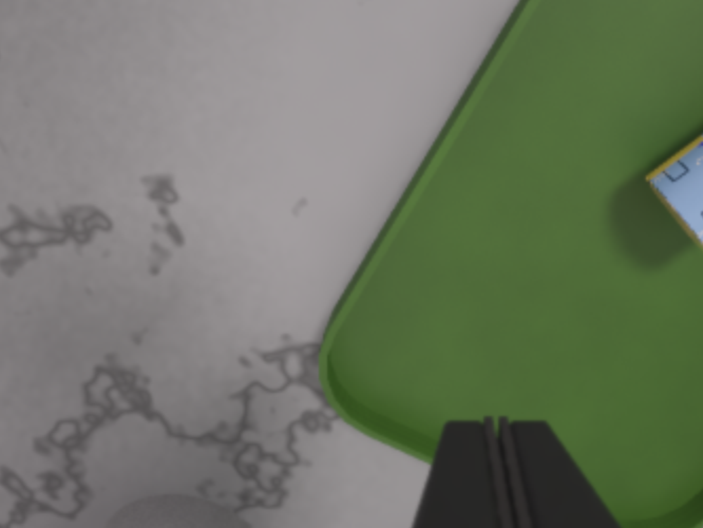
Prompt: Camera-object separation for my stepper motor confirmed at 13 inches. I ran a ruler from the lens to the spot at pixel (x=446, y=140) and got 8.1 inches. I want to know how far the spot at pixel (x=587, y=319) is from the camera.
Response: 9.5 inches.

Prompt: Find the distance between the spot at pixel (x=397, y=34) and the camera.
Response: 8.2 inches.

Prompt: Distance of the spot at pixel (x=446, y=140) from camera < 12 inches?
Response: Yes.

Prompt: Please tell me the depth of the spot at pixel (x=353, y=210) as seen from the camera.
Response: 9.2 inches.

